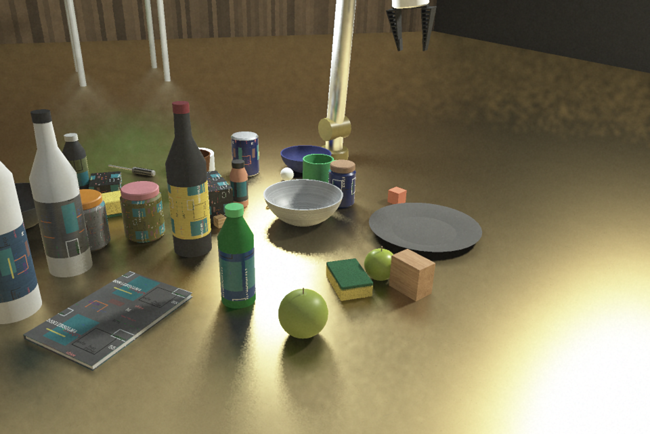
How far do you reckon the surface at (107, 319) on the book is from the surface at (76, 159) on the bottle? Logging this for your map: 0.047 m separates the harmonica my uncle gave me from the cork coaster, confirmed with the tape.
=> I'd say 0.613 m.
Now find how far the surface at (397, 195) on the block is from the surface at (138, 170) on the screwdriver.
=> Close to 0.707 m.
